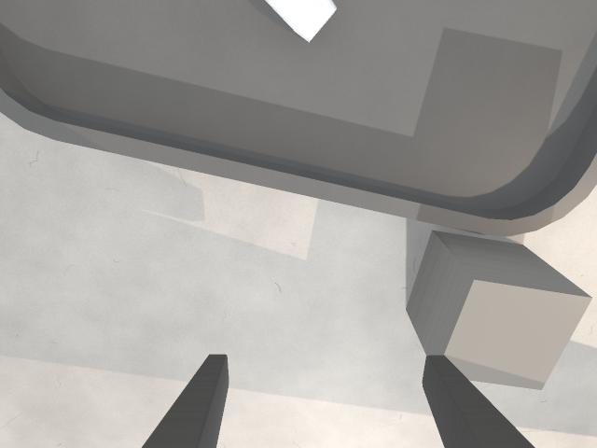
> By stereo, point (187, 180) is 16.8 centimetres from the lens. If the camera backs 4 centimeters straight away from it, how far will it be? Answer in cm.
20.8 centimeters
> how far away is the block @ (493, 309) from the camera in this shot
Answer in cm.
13.9 centimeters
